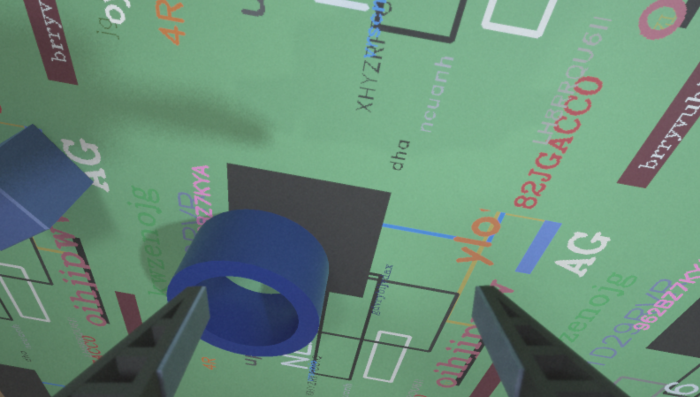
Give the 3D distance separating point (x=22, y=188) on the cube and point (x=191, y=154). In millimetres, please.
Estimated: 95 mm.
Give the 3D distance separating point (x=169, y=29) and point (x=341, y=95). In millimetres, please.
95 mm or so.
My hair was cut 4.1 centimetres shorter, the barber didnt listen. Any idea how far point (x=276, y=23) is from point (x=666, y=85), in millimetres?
They're about 196 mm apart.
